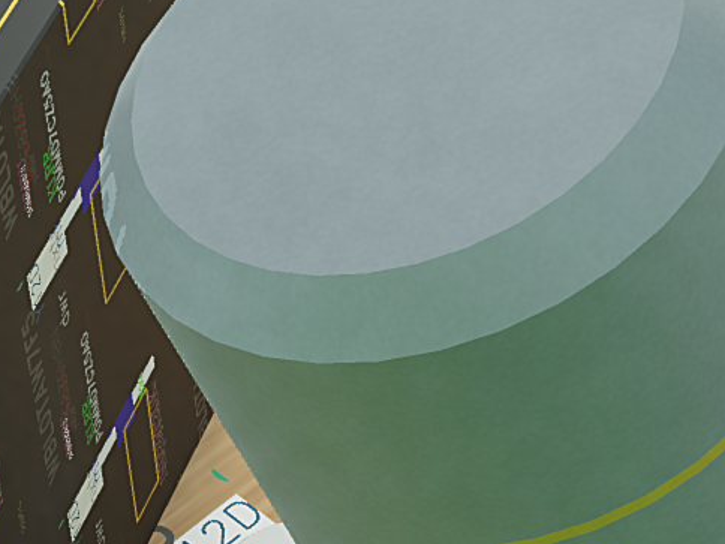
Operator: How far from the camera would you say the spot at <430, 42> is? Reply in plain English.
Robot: Looks like 0.293 m.
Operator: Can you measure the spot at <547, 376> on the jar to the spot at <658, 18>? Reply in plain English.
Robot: About 0.037 m, straight-line.
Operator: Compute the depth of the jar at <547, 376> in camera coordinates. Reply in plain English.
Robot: About 0.281 m.
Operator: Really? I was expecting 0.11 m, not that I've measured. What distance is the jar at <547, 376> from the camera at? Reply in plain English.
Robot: 0.281 m, roughly.
